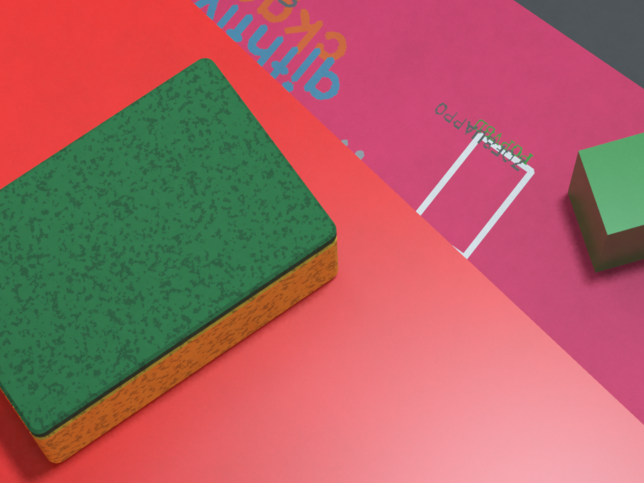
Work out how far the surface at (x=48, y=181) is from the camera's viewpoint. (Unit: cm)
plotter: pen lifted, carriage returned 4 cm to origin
That's 64.1 centimetres.
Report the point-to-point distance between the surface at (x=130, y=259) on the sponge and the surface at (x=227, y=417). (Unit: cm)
6 centimetres
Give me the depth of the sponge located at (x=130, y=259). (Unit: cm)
Depth: 63.3 centimetres.
